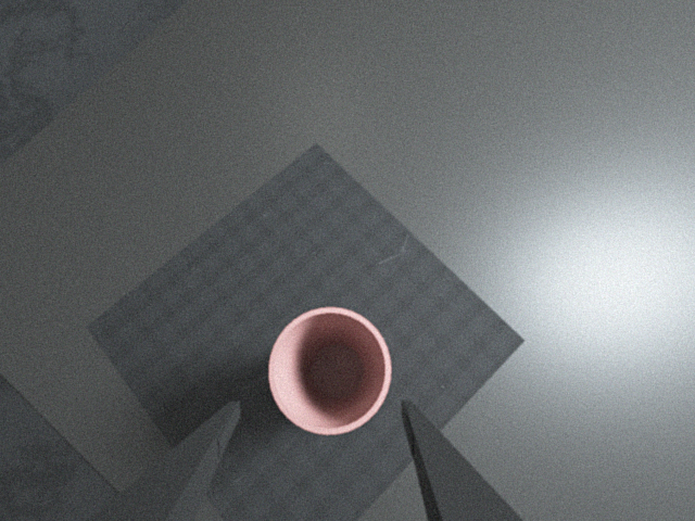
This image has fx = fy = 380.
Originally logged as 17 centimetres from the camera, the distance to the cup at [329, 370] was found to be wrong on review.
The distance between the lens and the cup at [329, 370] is 31.7 centimetres.
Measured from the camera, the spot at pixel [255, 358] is 32.5 centimetres away.
